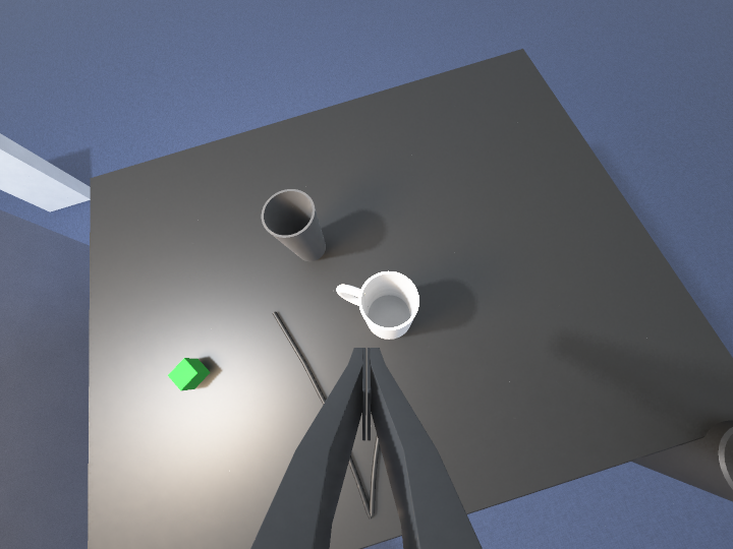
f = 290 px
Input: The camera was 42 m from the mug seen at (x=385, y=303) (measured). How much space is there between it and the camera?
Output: It looks closer to 41.6 centimeters, so I'd double-check that 42 m.
